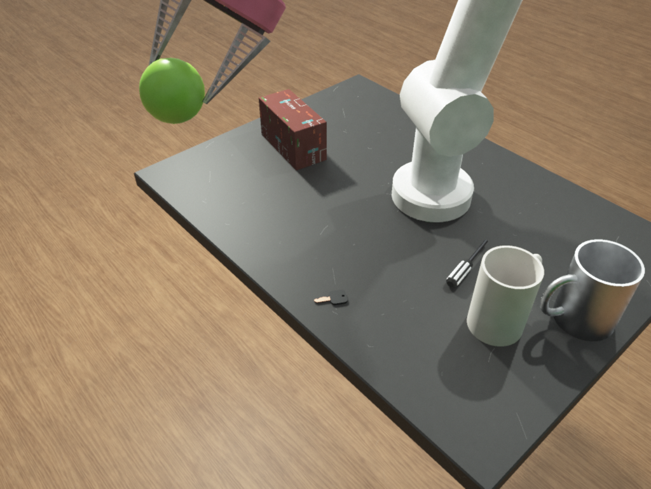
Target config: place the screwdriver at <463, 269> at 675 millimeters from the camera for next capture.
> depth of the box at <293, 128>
Along the camera's viewing axis, the box at <293, 128> is 972 millimeters out.
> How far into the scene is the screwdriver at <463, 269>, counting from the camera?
Along the camera's viewing axis, the screwdriver at <463, 269> is 821 millimeters out.
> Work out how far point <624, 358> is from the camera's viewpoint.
The depth at point <624, 358> is 1837 millimeters.
